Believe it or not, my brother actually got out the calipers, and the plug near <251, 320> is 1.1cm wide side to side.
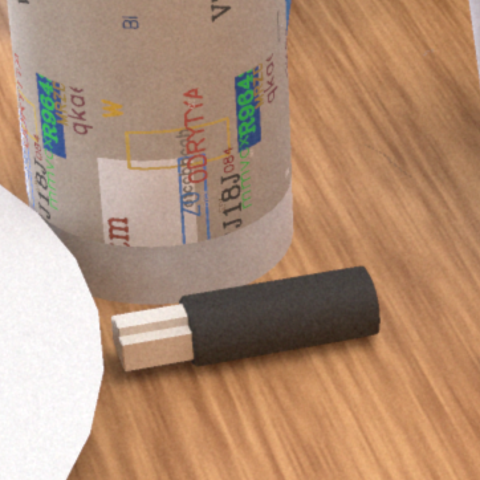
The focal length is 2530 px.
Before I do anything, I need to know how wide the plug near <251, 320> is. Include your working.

True size ~ 1.1 cm (as stated)
There's nothing to calculate: the width is 1.1 cm.
